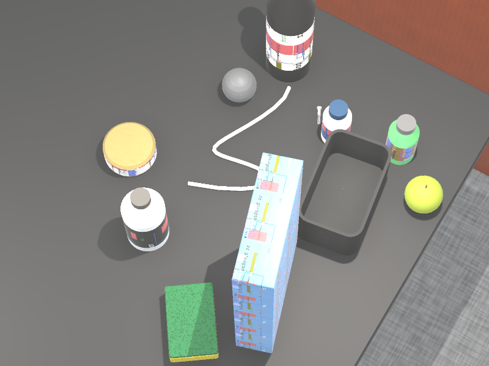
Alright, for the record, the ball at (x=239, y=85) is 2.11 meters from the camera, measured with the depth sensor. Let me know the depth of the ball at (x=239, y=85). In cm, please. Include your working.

Distance from the camera = 211.0 cm (as stated)
No estimate is needed, so the answer is 211.0 cm.
